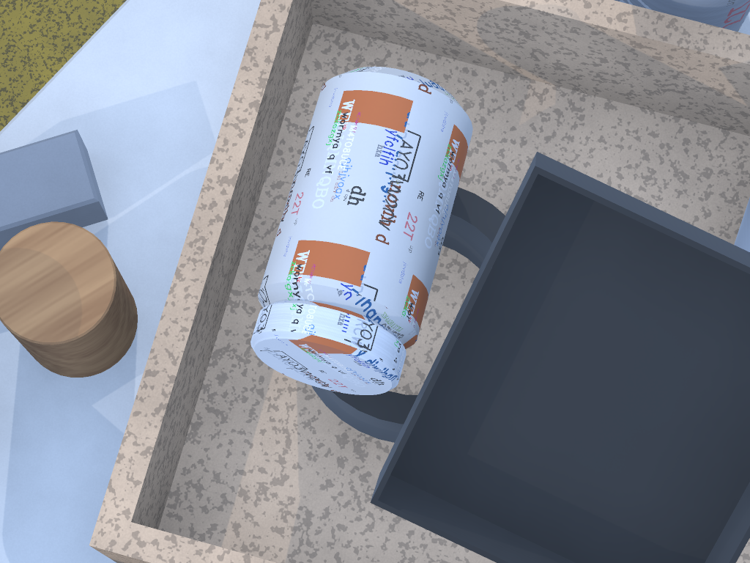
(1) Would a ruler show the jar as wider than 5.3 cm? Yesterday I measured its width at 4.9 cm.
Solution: nope
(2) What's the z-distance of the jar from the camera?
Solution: around 49.3 cm
